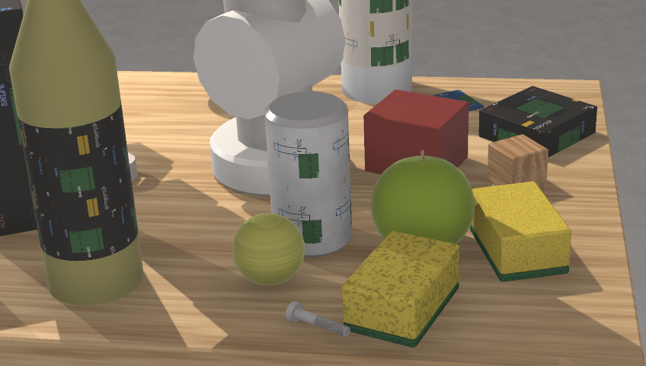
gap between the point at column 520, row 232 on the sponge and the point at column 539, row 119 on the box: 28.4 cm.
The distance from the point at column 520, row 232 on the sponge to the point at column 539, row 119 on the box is 28.4 cm.
